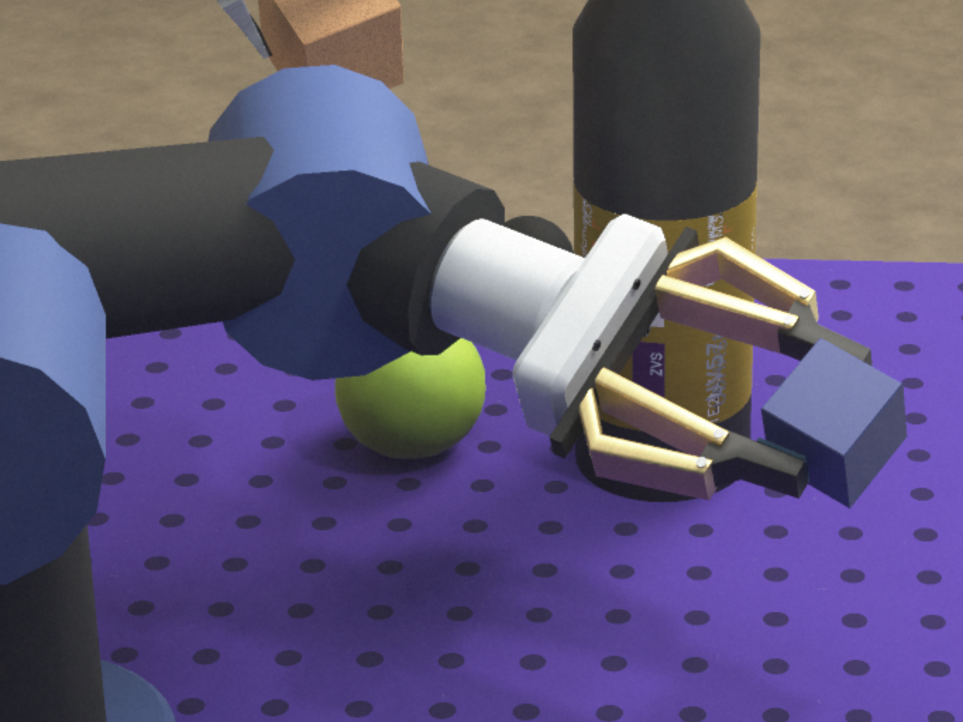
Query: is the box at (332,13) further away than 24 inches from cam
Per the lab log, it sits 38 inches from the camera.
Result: Yes.
